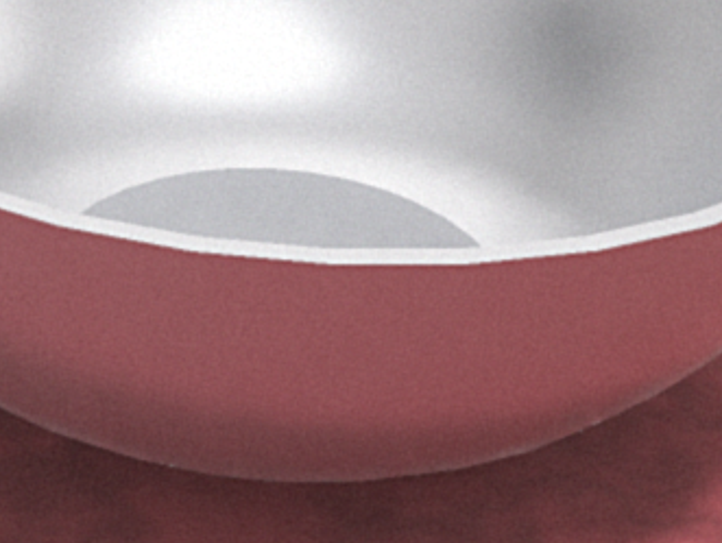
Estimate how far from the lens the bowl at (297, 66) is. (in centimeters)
44.7cm
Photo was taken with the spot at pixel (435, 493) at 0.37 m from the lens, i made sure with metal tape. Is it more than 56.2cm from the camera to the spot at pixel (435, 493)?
no
